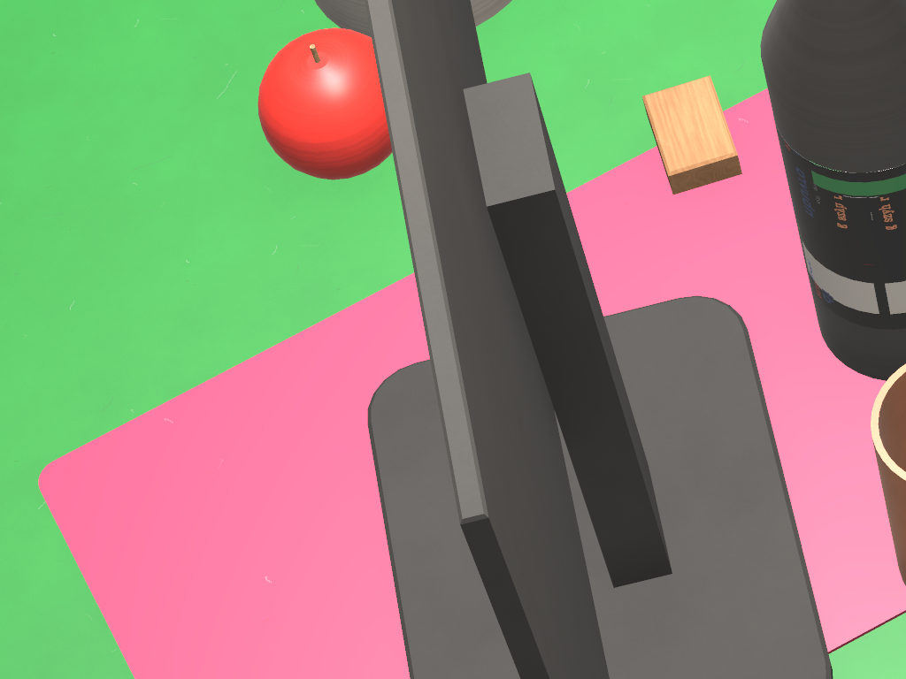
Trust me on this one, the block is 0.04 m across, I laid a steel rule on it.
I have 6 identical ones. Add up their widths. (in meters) 0.24 m
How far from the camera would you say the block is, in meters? 1.98 m
